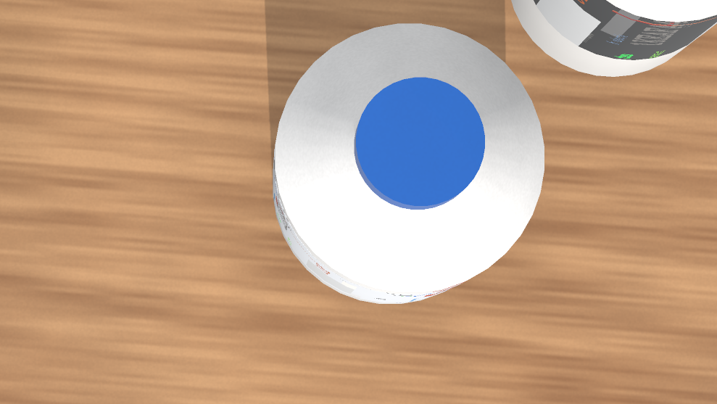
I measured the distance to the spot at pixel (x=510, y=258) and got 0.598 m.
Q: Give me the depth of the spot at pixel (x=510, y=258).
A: 0.598 m
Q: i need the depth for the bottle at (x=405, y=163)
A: 0.484 m
